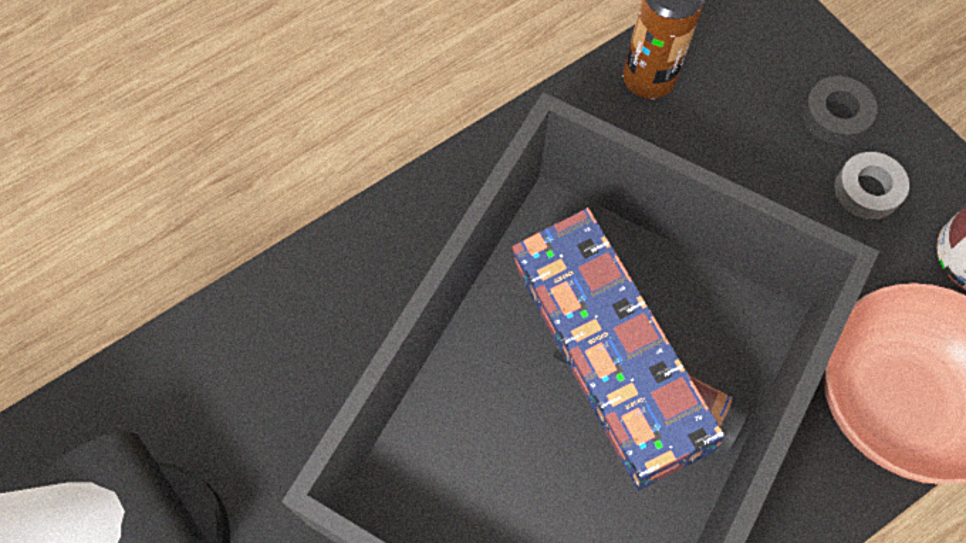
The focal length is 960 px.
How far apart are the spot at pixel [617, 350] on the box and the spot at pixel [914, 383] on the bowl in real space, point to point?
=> approx. 301 mm
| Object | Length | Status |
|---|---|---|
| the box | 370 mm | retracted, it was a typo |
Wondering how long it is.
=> approx. 211 mm
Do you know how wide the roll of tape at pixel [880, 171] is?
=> approx. 66 mm
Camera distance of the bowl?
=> approx. 832 mm
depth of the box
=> approx. 725 mm
